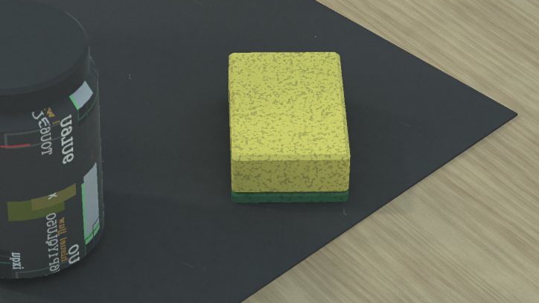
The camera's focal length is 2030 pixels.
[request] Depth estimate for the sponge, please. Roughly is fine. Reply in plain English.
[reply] The range from the camera to the sponge is 101 cm.
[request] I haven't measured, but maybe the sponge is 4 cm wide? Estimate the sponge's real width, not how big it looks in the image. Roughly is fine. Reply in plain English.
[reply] The physical width of the sponge comes out to 6 cm.
